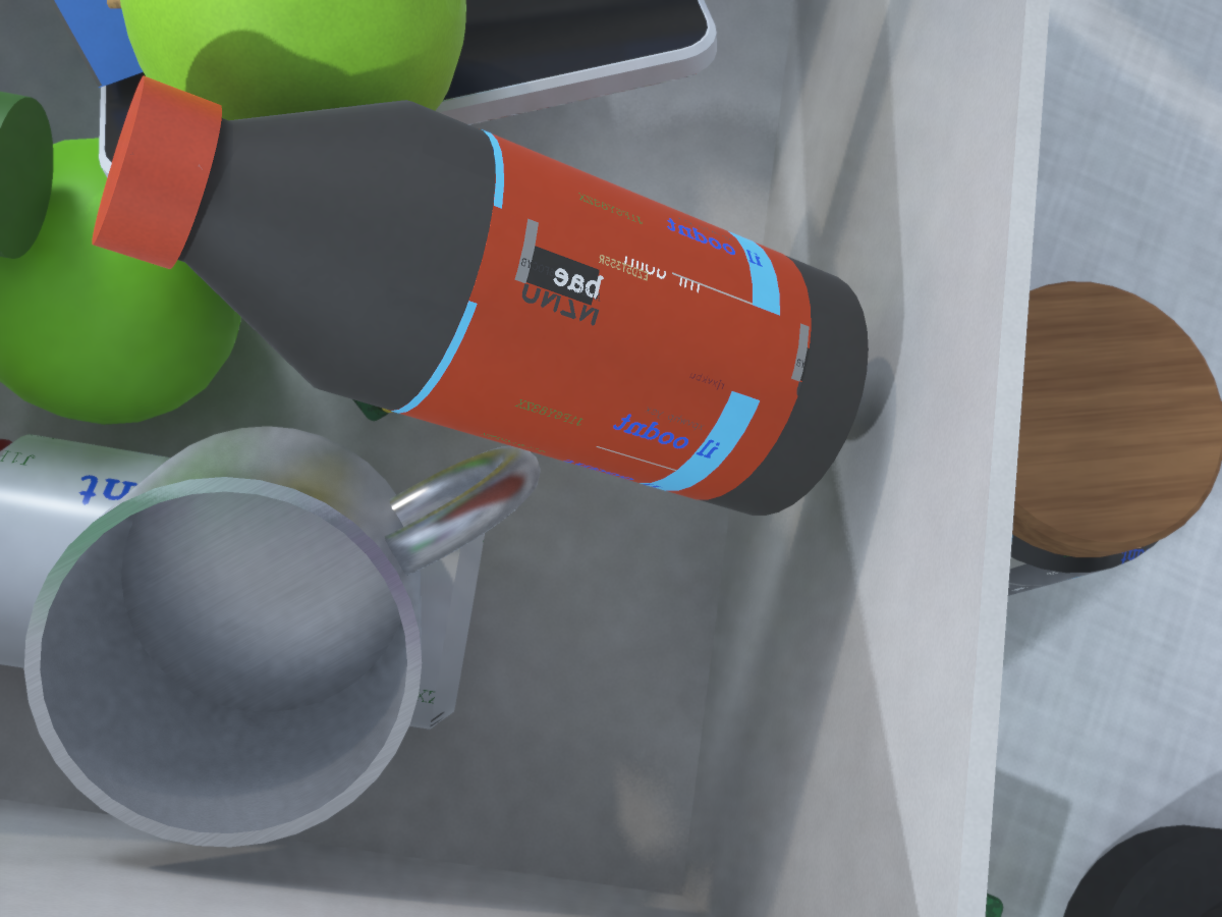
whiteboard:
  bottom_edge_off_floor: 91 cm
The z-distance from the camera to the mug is 33 cm.
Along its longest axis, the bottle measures 15 cm.
